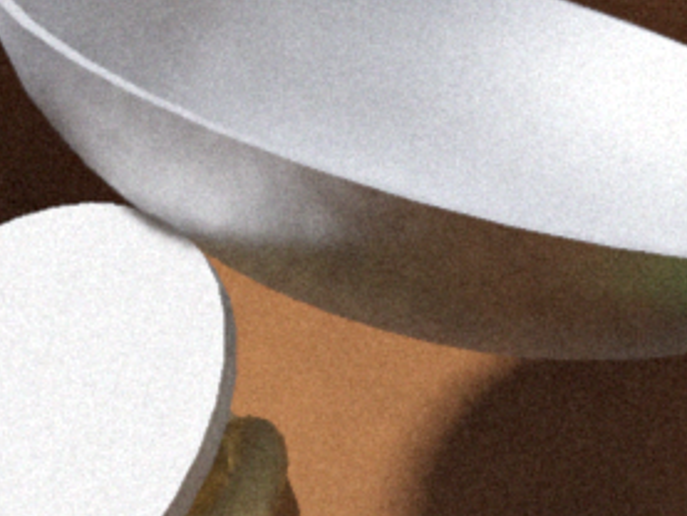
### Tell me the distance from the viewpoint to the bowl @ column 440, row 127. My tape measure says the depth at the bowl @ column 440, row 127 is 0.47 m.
0.47 m.

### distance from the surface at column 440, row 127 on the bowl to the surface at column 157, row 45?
0.067 m.

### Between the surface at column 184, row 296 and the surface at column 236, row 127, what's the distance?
0.11 m.

